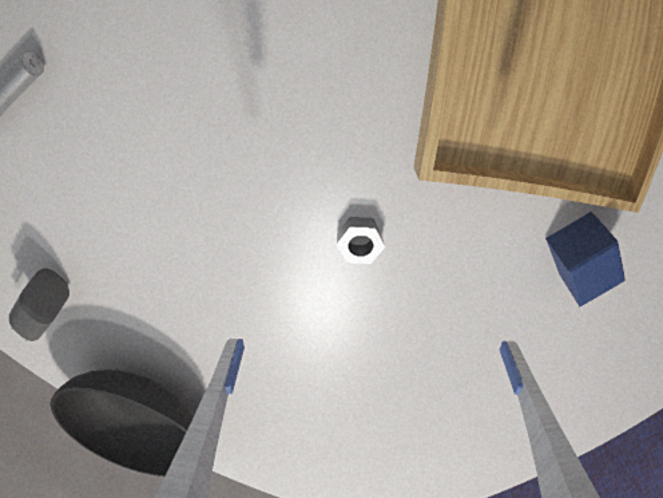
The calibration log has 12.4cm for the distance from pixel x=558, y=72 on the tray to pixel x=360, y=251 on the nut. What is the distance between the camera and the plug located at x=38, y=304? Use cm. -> Approx. 18.5cm.
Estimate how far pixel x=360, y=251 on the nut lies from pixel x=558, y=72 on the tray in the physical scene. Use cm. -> 12.4cm.
